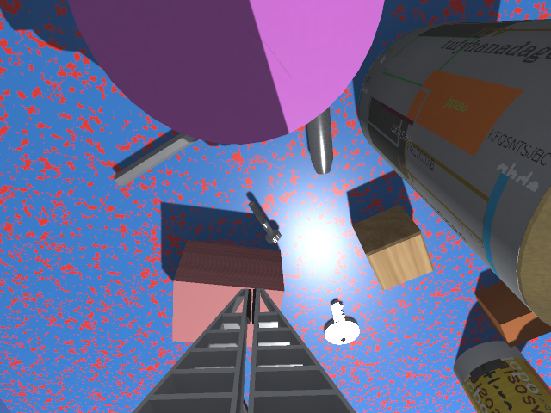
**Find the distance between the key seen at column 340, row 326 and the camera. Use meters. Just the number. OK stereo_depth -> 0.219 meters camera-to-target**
0.219

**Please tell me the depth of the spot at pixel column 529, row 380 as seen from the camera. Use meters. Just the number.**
0.212

